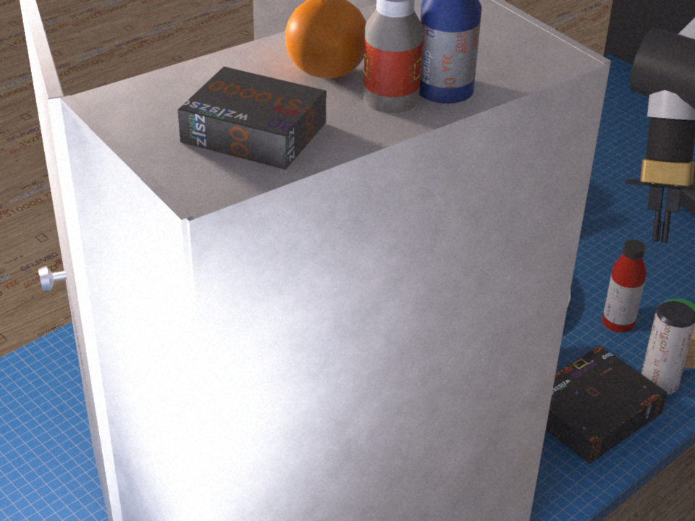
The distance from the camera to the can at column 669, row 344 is 62.6 in.
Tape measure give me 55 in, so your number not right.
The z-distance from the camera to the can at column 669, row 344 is 55 in.
